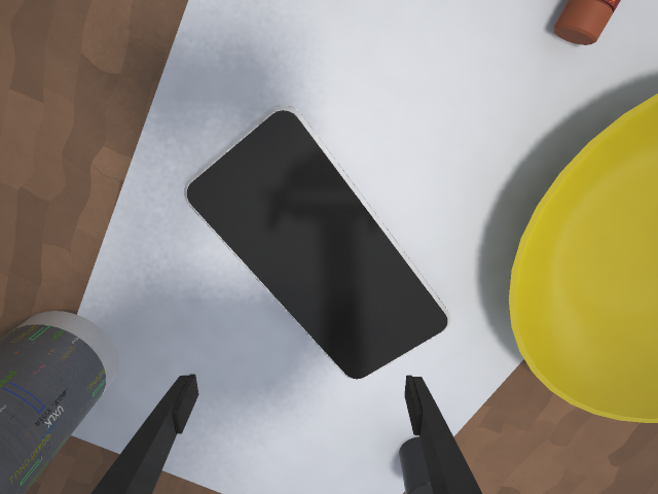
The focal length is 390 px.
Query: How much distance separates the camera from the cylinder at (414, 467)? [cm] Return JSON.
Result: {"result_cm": 24.6}
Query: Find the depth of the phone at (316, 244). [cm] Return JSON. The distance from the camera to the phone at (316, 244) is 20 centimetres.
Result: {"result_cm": 20}
